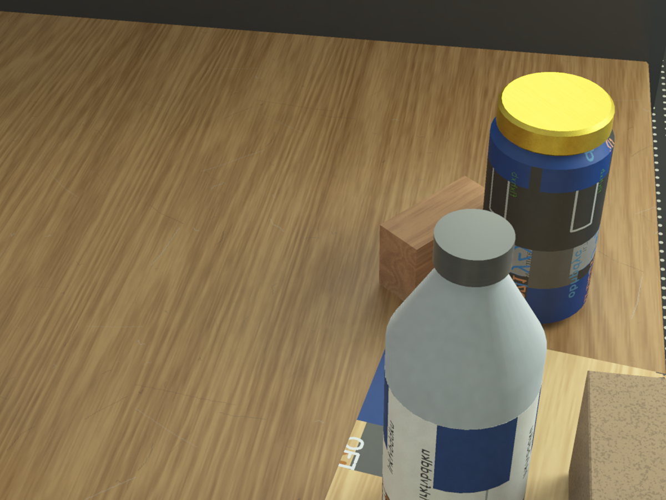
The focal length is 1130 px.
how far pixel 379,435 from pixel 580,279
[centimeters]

About 14.2 centimetres.

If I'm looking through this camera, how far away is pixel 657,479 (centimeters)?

Roughly 46.1 centimetres from the viewpoint.

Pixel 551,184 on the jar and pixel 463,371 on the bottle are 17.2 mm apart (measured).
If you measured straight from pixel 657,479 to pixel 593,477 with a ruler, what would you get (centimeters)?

About 2.6 centimetres, straight-line.

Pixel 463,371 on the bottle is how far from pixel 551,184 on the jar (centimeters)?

I think there's been a mix-up: it looks like 17.2 centimetres, not 17.2 mm.

